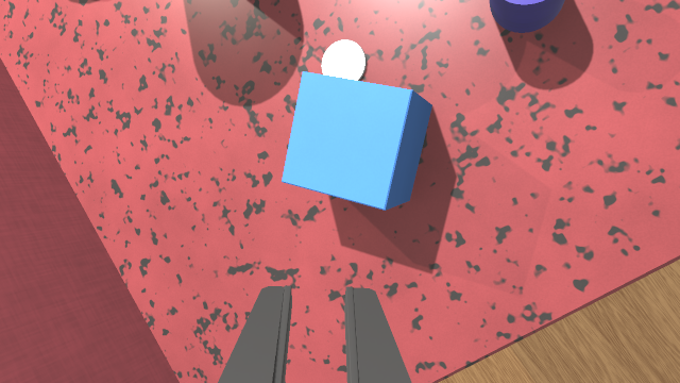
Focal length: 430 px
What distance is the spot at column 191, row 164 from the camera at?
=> Looks like 26 cm.
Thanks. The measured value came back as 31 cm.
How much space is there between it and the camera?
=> That's given as 31 cm.
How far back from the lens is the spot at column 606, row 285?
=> The camera is 22 cm from the spot at column 606, row 285.
